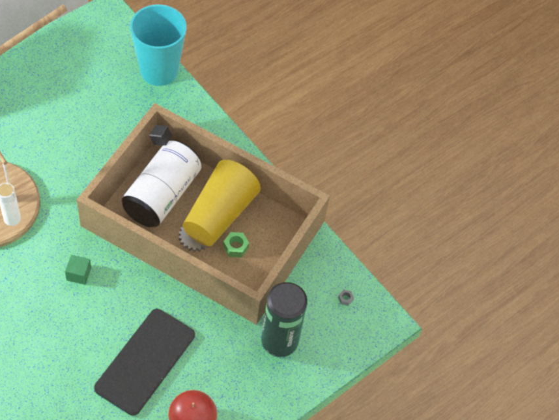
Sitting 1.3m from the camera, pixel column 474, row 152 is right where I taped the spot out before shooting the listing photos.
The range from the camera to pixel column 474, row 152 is 1.3m.
